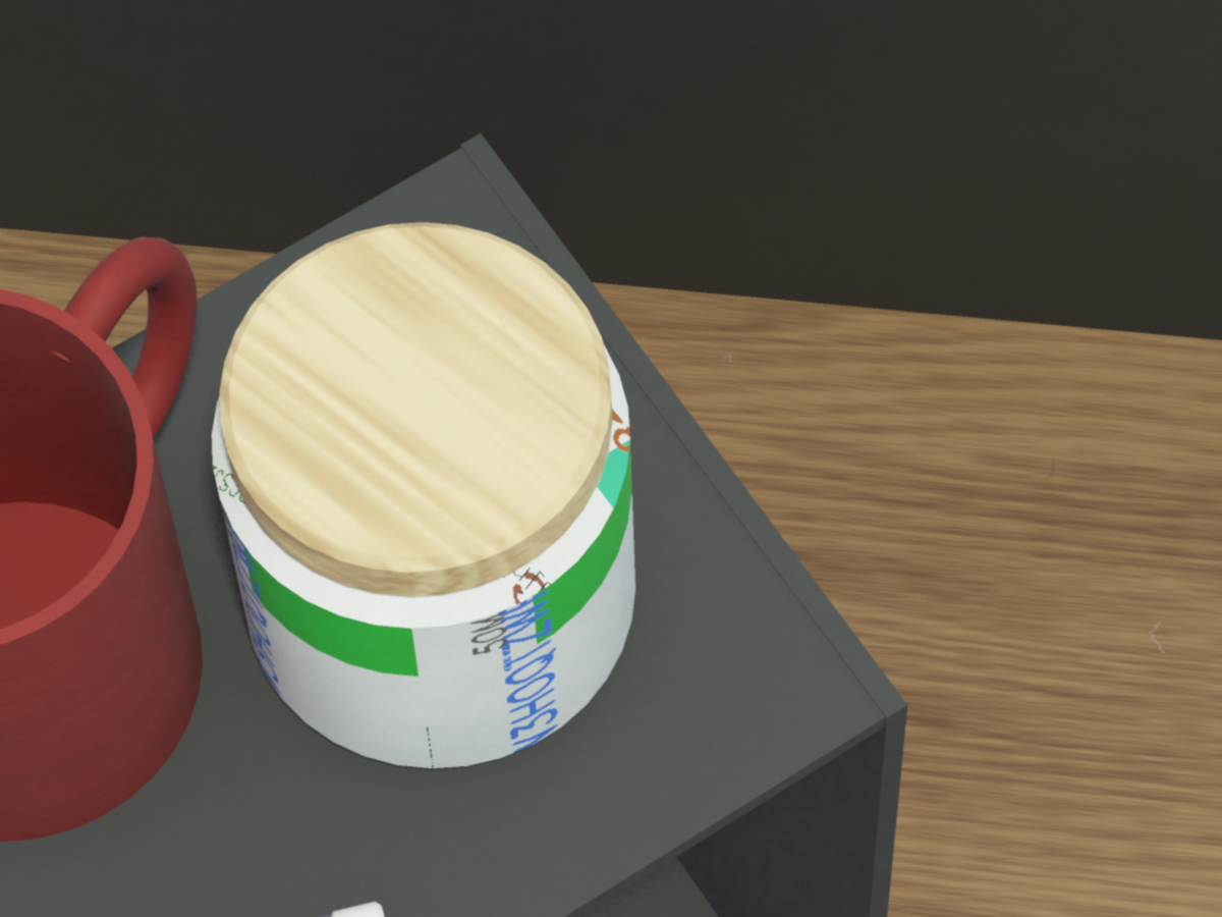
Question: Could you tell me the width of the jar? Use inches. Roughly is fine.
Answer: 3

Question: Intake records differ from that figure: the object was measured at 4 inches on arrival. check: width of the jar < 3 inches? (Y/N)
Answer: N

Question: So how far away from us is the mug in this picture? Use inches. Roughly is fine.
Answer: 49

